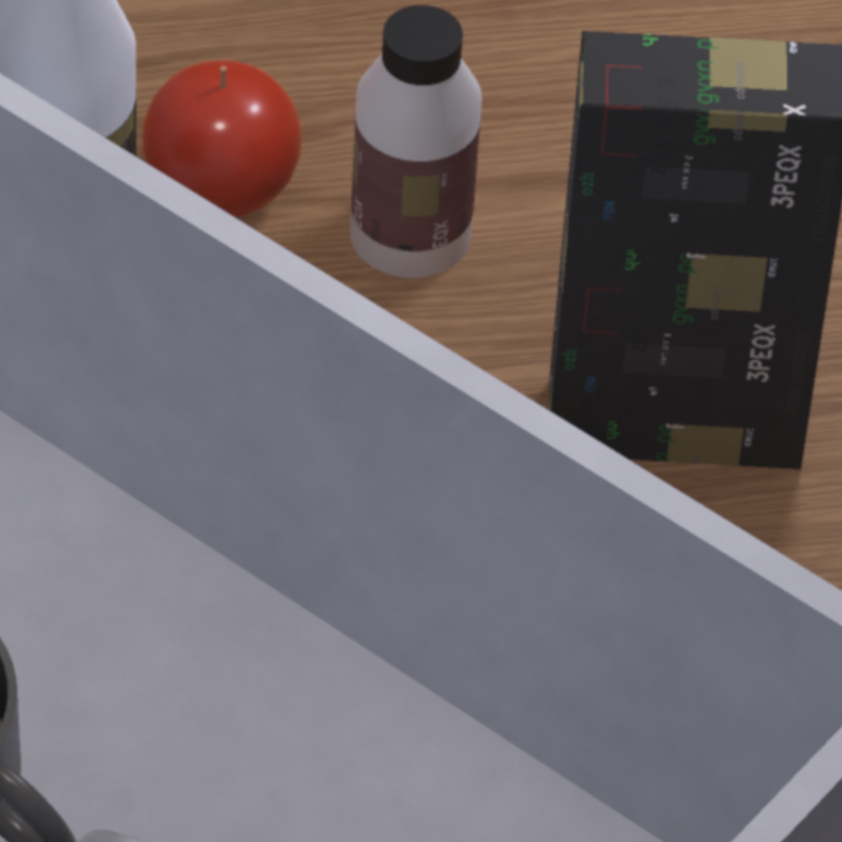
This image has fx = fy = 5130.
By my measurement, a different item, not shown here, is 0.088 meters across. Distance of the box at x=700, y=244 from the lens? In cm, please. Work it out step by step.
Real size ≈ 9.7 cm
Edges: (562, 235), (832, 261)
Size in pixels = √((832 - 562)² + (261 - 235)²) = 271 px
Depth = focal length · real size / size in pixels = 5130 · 9.7 / 271 = 183.6 cm
